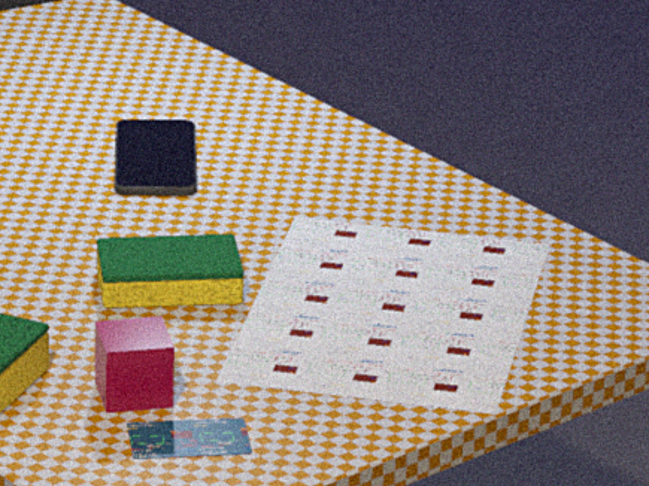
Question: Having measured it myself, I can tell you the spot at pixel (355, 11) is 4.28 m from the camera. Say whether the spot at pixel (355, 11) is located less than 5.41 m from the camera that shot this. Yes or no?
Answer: yes

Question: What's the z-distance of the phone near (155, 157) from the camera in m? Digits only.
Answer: 2.44

